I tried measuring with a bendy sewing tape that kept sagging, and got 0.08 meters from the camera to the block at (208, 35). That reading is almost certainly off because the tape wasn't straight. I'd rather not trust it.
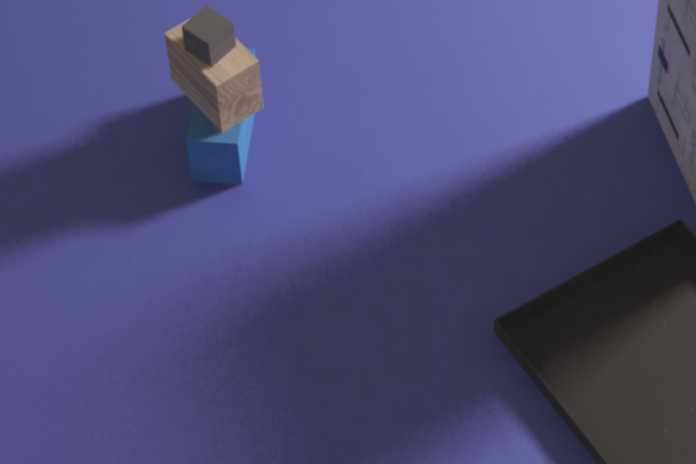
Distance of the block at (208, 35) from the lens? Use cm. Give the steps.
Real size ≈ 4.8 cm
Endpoints: (191, 18), (226, 53)
Size in pixels = √((226 - 191)² + (53 - 18)²) = 49 px
Focal length ≈ 2300 px
Depth = focal length × real size / size in pixels = 2300 × 4.8 / 49 = 225.3 cm
